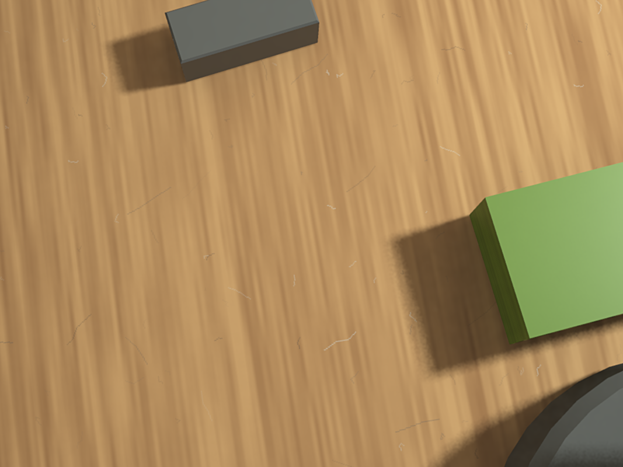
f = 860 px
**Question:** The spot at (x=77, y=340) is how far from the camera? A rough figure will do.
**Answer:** 30 cm.

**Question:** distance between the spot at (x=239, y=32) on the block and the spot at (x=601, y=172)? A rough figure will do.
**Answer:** 13 cm.

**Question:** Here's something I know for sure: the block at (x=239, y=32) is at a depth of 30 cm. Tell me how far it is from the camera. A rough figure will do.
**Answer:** 30 cm.

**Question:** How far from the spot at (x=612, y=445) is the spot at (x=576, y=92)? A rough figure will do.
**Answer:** 13 cm.

